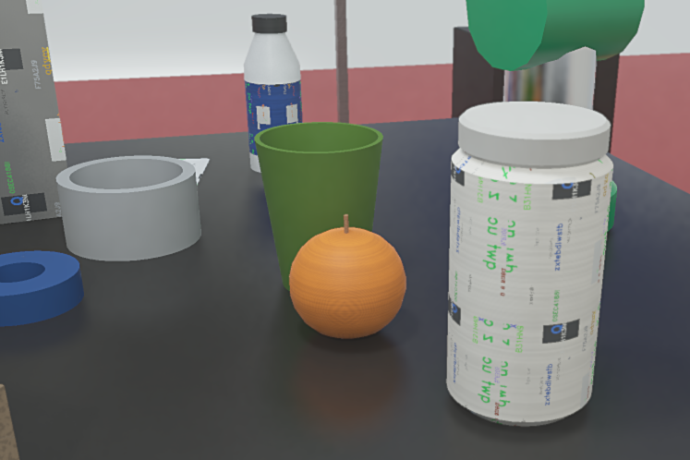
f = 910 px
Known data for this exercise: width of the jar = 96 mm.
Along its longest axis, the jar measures 209 mm.
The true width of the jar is 96 mm.
